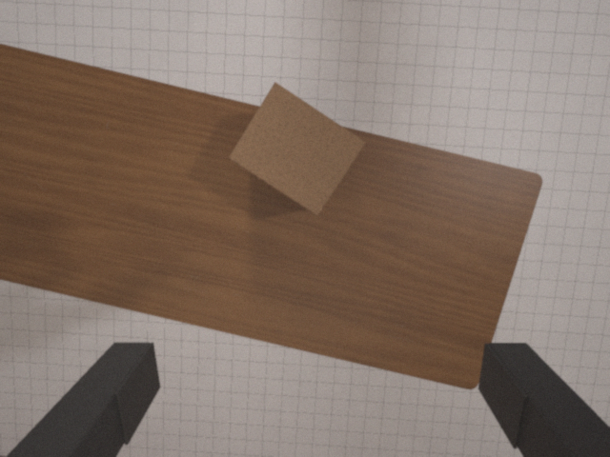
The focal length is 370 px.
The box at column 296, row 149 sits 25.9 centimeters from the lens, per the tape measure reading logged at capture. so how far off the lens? 25.9 centimeters
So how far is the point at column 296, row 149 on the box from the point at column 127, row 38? 21.1 centimeters
